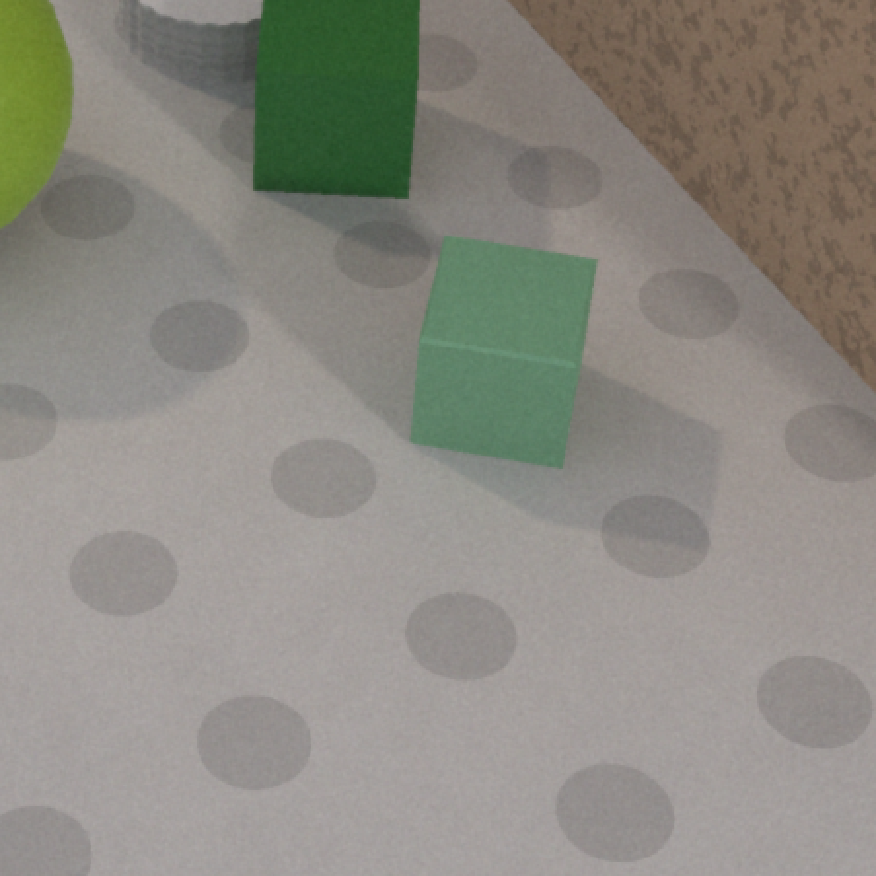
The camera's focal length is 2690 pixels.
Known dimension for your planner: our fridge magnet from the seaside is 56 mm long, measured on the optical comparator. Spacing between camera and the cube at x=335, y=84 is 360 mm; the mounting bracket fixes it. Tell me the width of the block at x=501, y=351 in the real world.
roughly 19 mm

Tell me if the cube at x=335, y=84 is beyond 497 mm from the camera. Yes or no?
no

